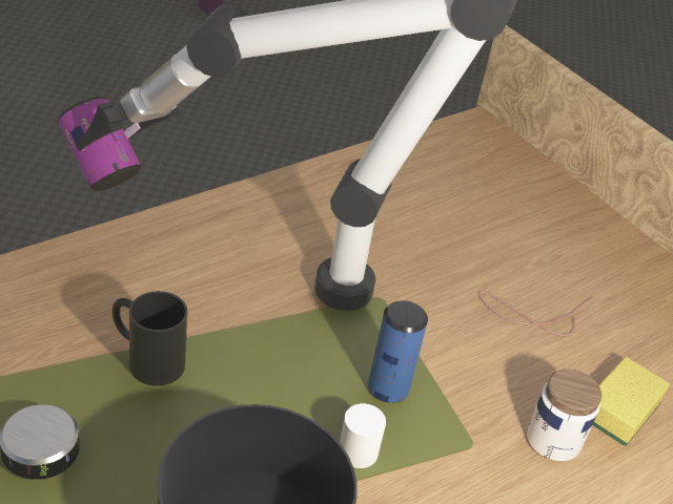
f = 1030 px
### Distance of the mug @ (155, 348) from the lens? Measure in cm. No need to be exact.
121 cm.

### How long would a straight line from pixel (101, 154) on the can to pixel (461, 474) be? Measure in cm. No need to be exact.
62 cm.

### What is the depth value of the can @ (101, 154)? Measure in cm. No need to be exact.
136 cm.

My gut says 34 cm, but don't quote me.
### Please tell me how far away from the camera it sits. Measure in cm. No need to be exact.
136 cm.

